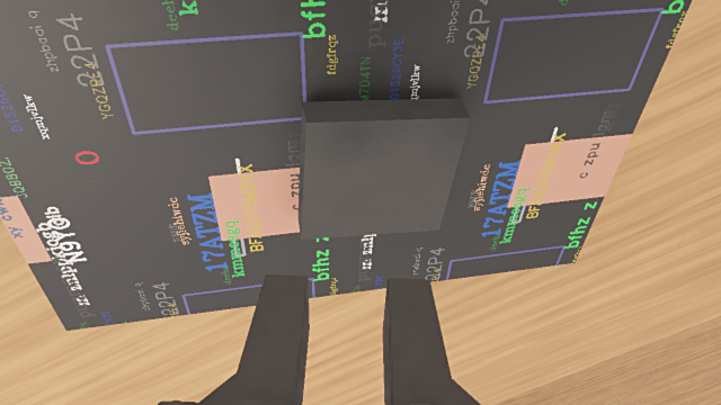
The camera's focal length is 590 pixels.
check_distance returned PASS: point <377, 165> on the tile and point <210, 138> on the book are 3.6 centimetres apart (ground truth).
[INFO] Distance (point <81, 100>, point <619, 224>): 15.8 centimetres
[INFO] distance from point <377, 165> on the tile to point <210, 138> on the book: 3.6 centimetres
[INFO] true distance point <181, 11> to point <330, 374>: 15.5 centimetres
